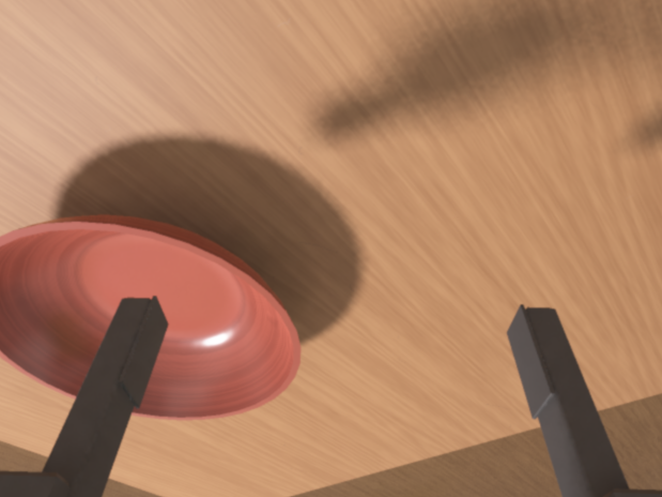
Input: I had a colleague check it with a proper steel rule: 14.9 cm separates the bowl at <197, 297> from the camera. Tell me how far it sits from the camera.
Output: 14.9 cm.
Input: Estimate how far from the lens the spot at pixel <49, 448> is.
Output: The depth is 24.4 cm.
